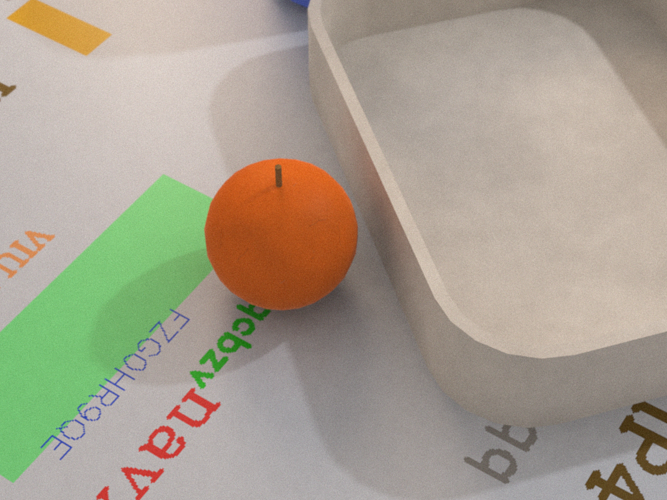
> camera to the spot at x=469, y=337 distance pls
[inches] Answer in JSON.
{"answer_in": 18.2}
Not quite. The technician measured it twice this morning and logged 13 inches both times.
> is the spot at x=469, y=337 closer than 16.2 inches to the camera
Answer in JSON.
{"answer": true}
